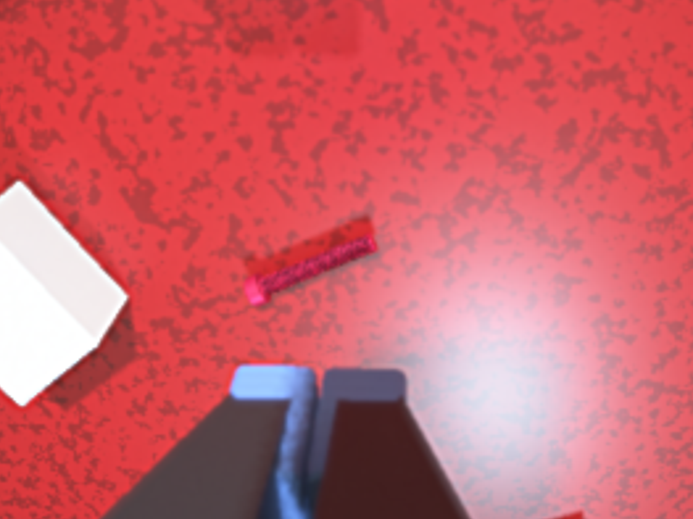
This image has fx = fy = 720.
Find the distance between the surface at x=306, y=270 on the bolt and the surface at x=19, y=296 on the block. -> I'd say 0.056 metres.
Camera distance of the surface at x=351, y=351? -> Looks like 0.152 metres.
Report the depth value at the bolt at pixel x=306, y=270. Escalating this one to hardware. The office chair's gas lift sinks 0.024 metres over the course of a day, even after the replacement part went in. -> Depth: 0.139 metres.
